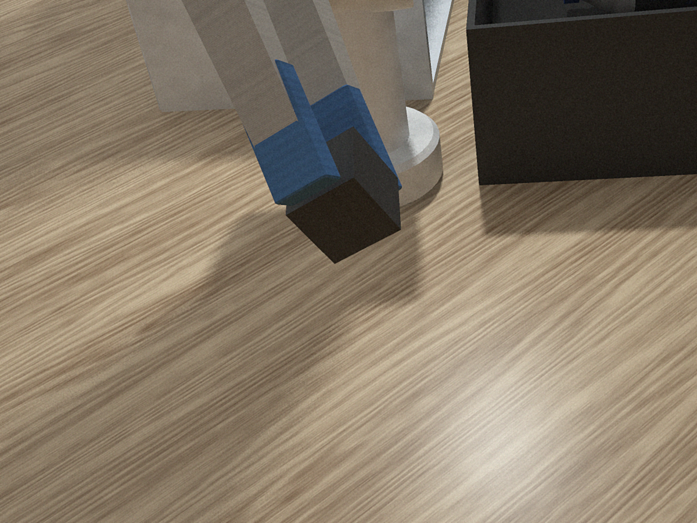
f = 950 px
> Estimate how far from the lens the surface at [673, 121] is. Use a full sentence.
The camera depth at the surface at [673, 121] is 628 millimetres.
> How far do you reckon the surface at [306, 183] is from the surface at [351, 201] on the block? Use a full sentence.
The direct distance between the surface at [351, 201] on the block and the surface at [306, 183] works out to 16 millimetres.
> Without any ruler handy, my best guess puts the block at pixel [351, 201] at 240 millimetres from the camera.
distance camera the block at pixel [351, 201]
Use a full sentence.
The block at pixel [351, 201] sits 253 millimetres from the camera.
